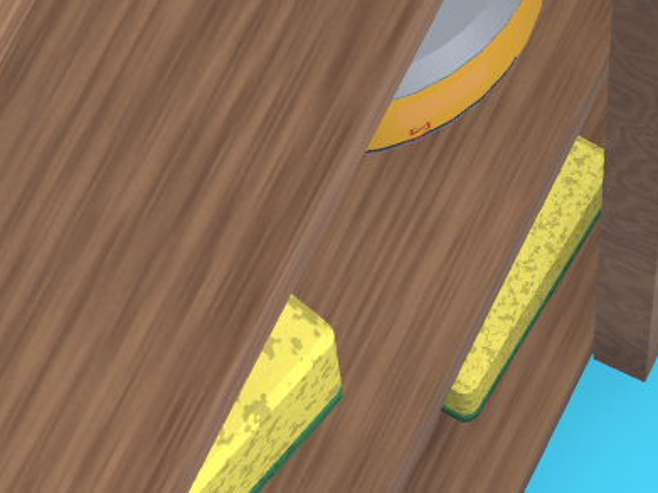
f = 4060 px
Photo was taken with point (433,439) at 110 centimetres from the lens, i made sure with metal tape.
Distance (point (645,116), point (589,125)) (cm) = 20.6
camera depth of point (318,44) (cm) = 67
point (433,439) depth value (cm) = 110
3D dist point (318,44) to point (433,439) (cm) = 44
